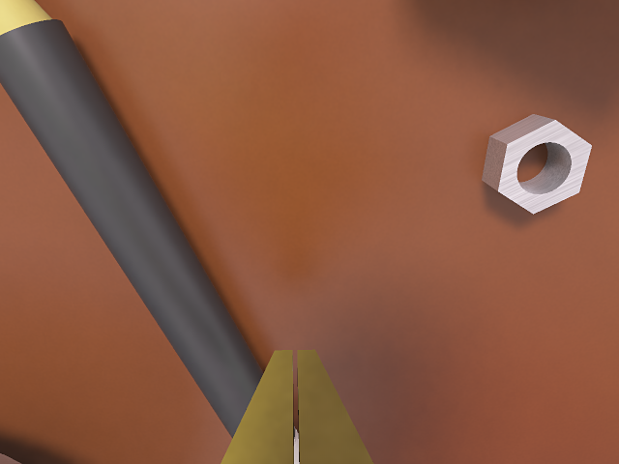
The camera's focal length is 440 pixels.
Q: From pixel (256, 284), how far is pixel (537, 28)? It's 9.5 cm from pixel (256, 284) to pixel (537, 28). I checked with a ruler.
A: 9.5 cm
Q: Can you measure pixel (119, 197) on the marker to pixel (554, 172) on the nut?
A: 10.5 cm
